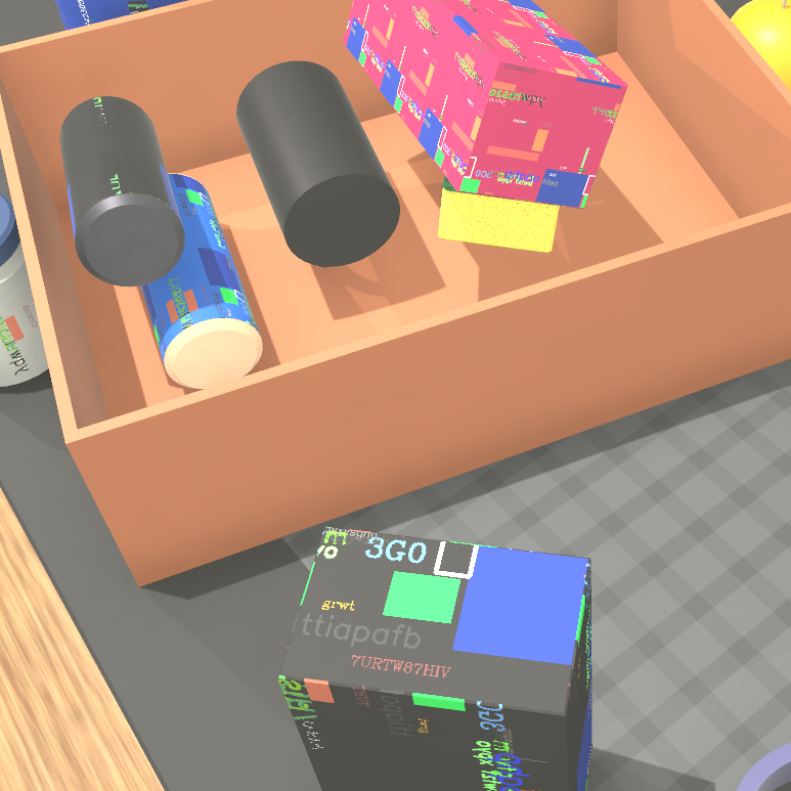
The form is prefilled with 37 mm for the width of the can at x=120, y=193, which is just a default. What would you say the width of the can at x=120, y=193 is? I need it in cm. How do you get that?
Depth ≈ 68.0 cm
Opposite edges: (69, 205), (168, 177)
Apparent size = √((168 - 69)² + (205 - 177)²) = 103 px
Focal length ≈ 1330 px
Actual size = depth · apparent size / focal length = 68.0 · 103 / 1330 = 5.3 cm
